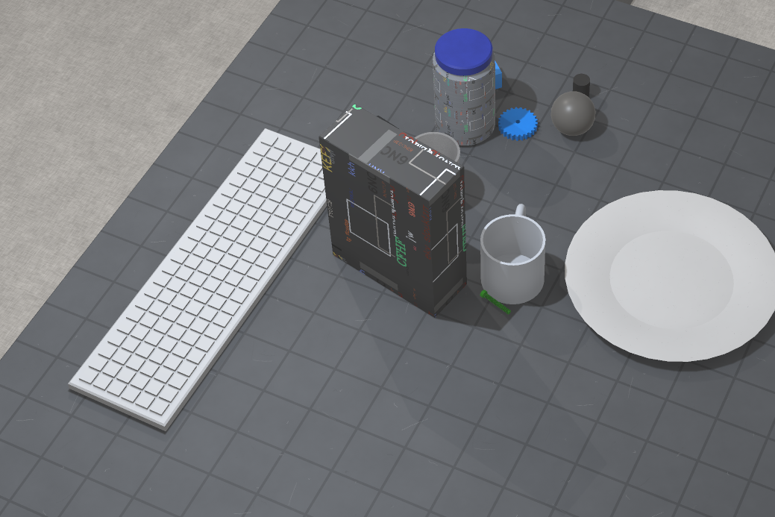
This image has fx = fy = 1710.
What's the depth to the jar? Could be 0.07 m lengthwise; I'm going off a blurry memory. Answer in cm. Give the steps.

Real size ~ 15.2 cm
Edges: (463, 28), (463, 145)
Size in the image = 145 - 28 = 117 px
Depth = focal length * real size / size in the image = 1710 * 15.2 / 117 = 222.2 cm
